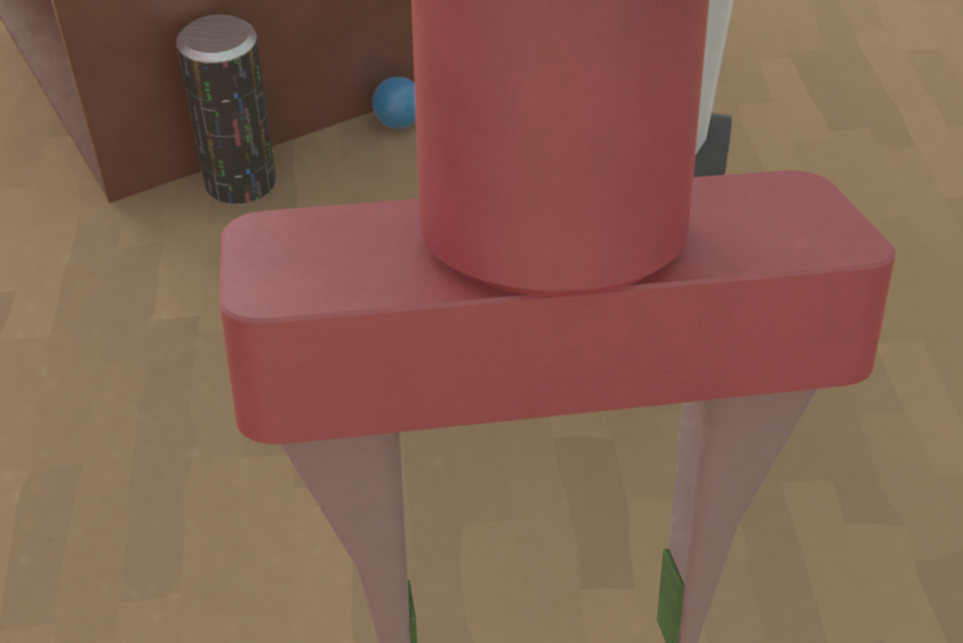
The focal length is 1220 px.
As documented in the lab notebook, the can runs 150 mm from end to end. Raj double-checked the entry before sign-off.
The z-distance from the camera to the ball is 1013 mm.
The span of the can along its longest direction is 150 mm.
